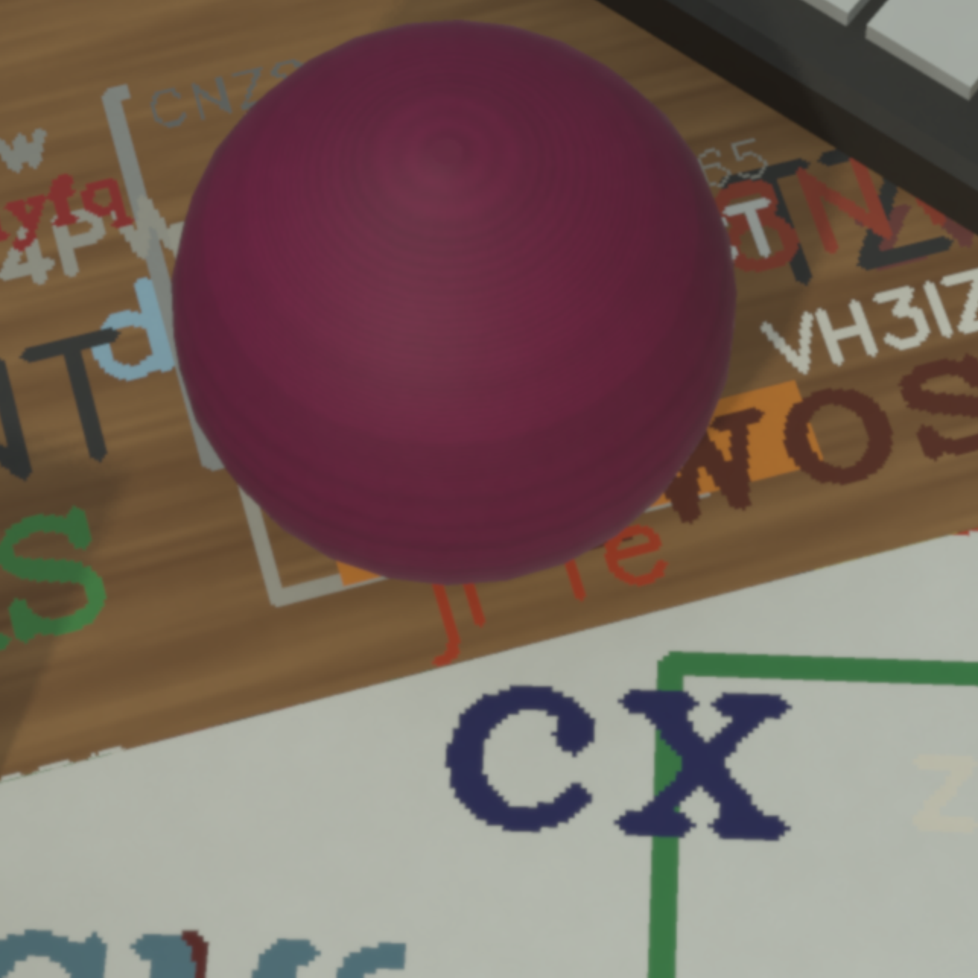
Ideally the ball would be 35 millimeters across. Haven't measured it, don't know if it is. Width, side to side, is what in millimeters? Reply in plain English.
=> roughly 65 millimeters
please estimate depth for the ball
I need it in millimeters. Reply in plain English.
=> Roughly 442 millimeters from the viewpoint.
